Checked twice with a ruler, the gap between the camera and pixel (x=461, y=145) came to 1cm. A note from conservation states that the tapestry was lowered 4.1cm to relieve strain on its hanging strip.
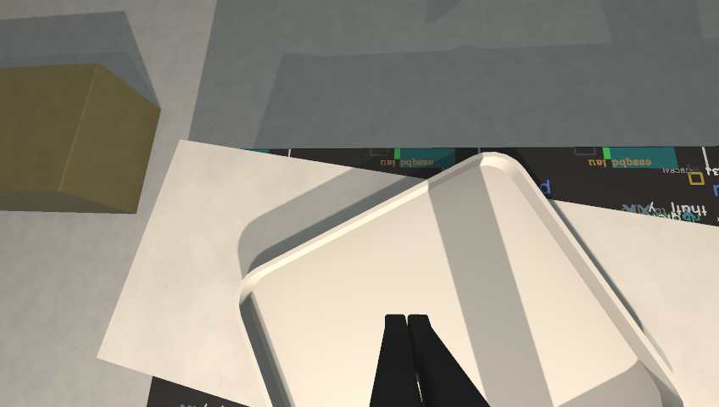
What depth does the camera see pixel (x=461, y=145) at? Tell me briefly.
About 123.2cm, going by the photo. Is 1cm a typo?
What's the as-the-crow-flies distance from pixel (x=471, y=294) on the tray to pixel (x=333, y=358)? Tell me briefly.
Approximately 14.6cm.
